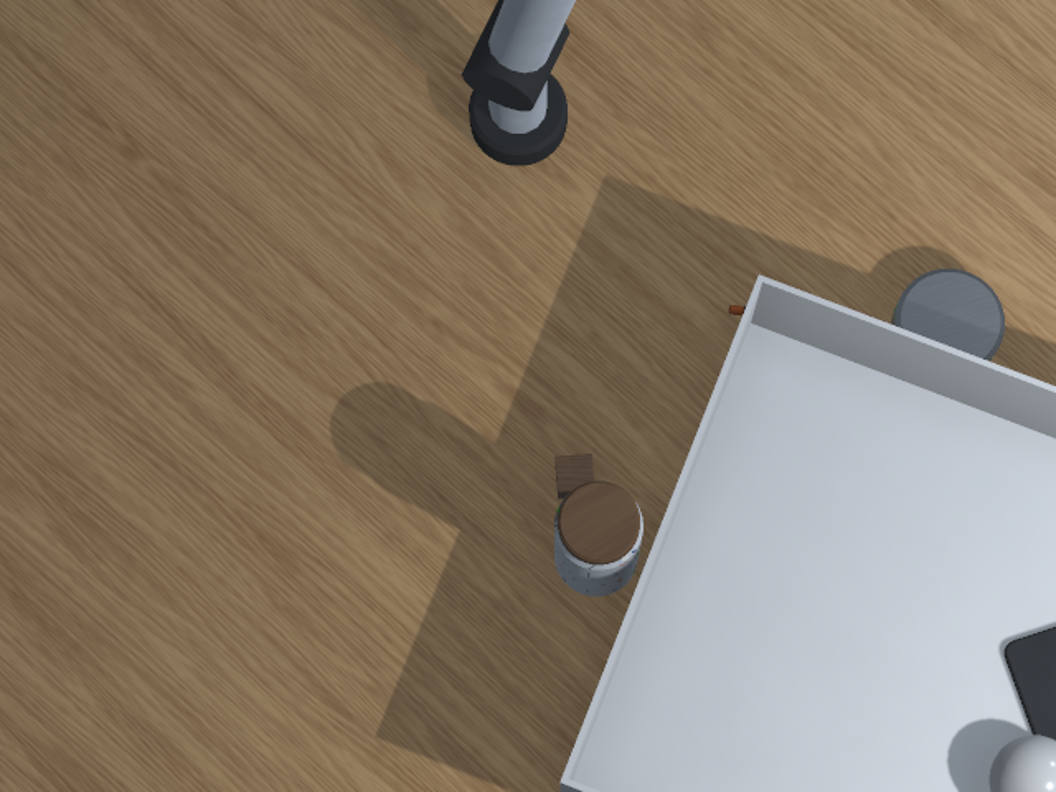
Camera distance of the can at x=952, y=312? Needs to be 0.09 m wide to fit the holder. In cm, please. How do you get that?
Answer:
Real size ≈ 8.0 cm
Edges: (907, 289), (1004, 326)
Apparent size = √((1004 - 907)² + (326 - 289)²) = 104 px
Focal length ≈ 2580 px
Distance = focal length · real size / apparent size = 2580 · 8.0 / 104 = 198.5 cm
